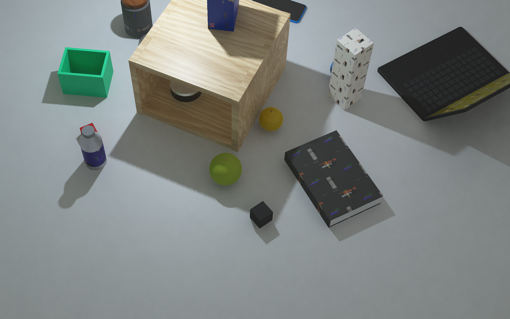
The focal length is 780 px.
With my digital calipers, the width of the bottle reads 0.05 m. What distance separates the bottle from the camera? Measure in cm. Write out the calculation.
Actual size = 5.0 cm (given)
Edge pixels: (81, 150), (103, 145)
Apparent size = sqrt((103 - 81)^2 + (150 - 145)^2) = 23 px
Distance from the camera = focal length * actual size / apparent size = 780 * 5.0 / 23 = 169.6 cm
